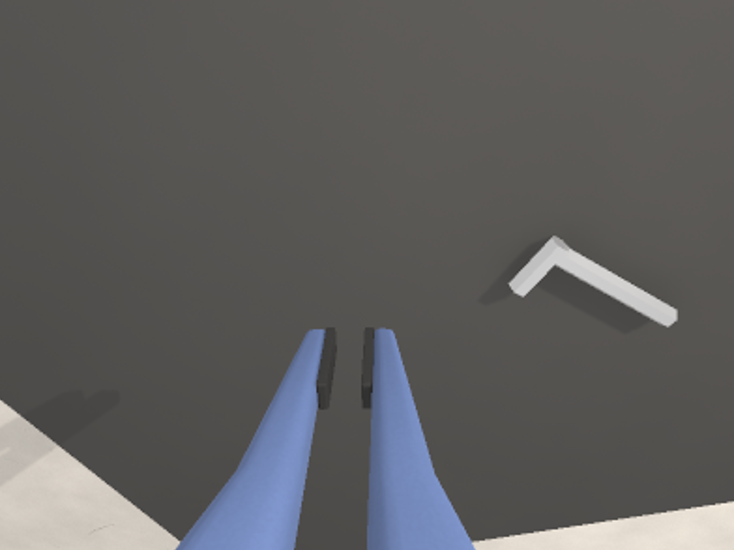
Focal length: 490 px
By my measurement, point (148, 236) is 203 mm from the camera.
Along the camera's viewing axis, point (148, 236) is 203 mm out.
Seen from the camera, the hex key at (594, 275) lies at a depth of 185 mm.
